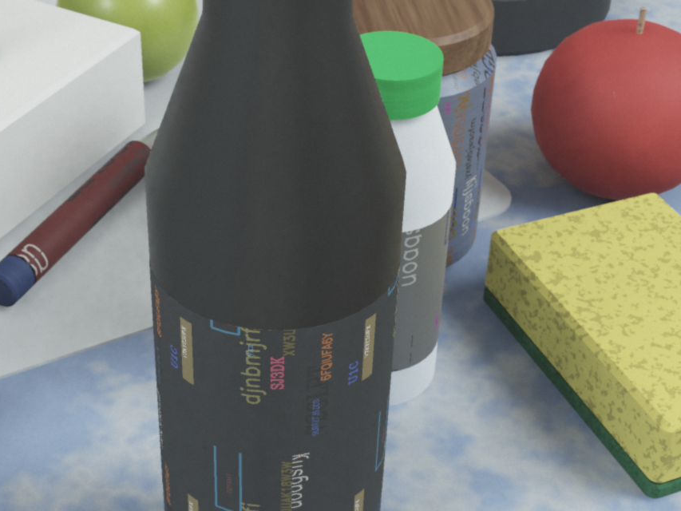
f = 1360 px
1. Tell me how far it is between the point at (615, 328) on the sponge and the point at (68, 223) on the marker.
~20.3 centimetres
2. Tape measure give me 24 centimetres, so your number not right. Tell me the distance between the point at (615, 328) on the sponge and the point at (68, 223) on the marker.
The stated value is 24 centimetres.
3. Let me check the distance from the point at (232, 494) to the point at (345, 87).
It comes to 13 centimetres.
